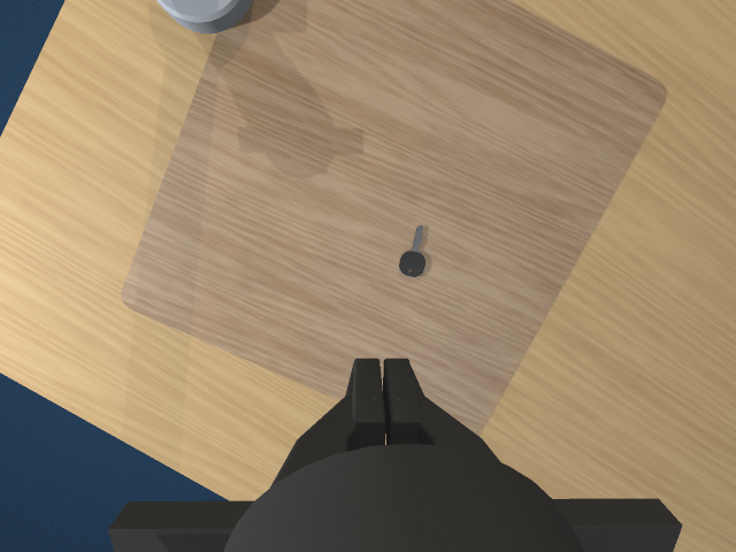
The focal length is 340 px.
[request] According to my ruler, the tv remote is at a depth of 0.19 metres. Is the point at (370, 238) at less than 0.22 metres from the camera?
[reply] no
